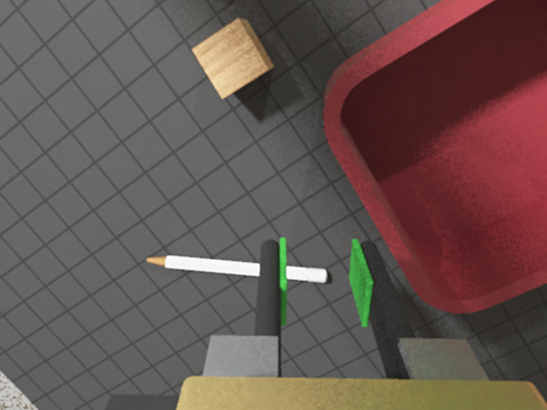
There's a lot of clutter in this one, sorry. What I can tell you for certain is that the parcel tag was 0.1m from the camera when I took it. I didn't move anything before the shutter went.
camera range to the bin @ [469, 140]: 0.25m
